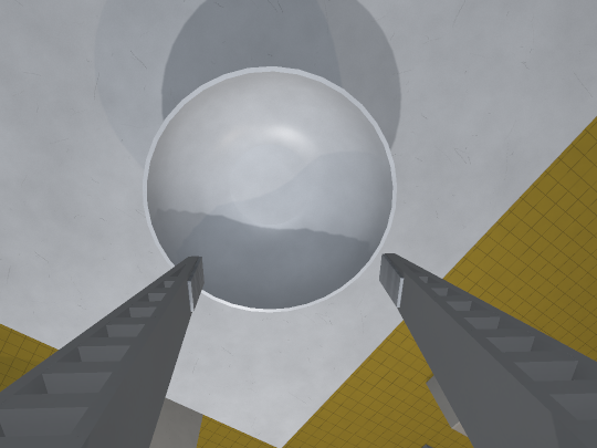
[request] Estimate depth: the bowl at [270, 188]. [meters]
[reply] 0.293m.
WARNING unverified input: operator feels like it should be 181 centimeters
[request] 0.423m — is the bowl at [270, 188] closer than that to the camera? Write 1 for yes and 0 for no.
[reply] 1
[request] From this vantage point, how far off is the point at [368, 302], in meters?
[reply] 0.35m.
